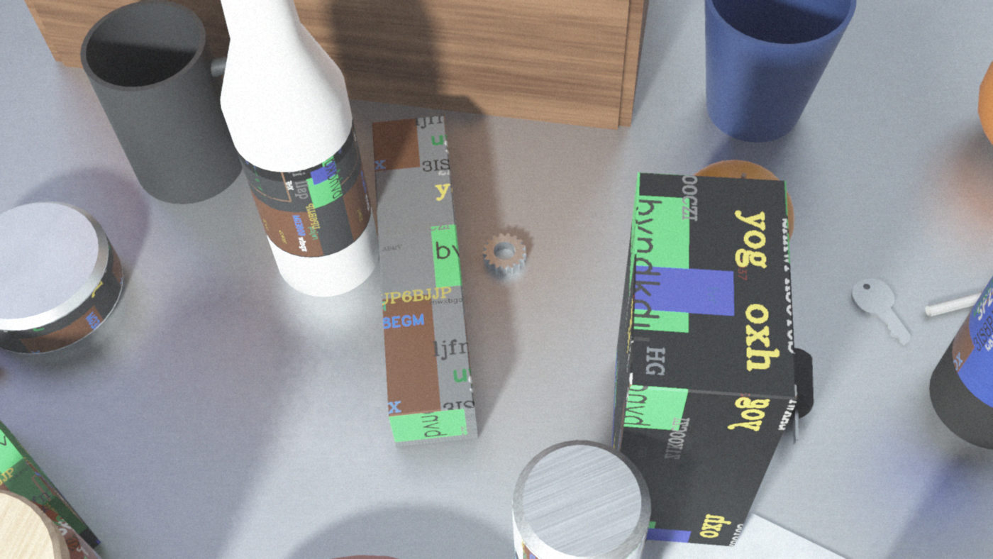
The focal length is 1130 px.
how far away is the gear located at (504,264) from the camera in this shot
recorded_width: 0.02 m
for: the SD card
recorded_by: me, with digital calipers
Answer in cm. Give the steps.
Actual size ≈ 2.4 cm
Edge pixels: (483, 254), (525, 254)
Size in the image = 525 − 483 = 42 px
Distance from the camera = focal length × actual size / size in the image = 1130 × 2.4 / 42 = 64.6 cm
